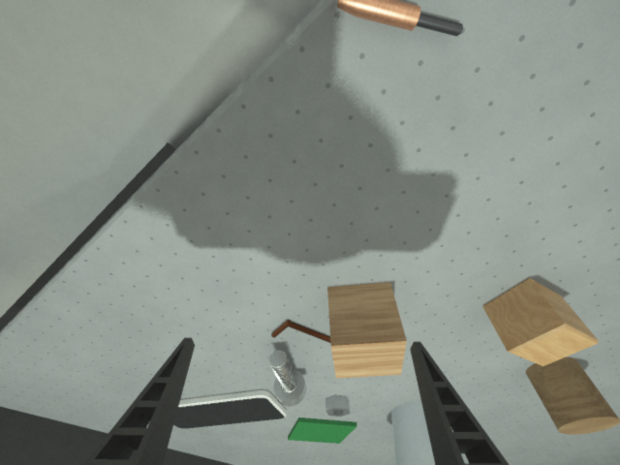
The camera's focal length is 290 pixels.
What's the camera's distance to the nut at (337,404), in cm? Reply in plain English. 32.4 cm, roughly.
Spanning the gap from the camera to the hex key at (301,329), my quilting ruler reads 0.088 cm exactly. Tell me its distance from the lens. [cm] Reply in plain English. About 23.6 cm, going by the photo. Is 0.088 cm a typo?
